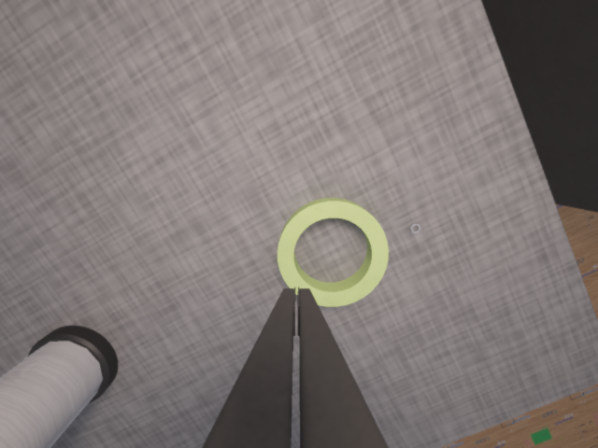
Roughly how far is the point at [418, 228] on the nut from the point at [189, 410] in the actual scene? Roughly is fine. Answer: 34 centimeters
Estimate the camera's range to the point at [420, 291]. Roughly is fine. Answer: 34 centimeters
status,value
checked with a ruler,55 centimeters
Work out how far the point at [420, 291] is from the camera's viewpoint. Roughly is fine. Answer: 55 centimeters
